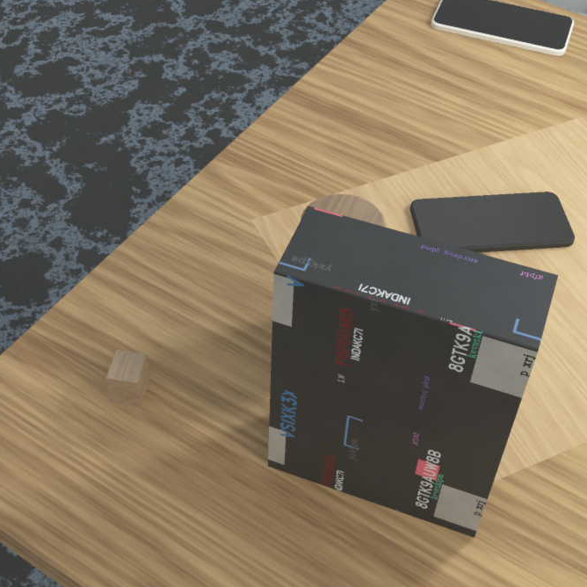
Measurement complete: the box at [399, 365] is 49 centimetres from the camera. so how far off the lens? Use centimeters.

49 centimetres

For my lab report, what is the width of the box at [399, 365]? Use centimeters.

around 12 centimetres

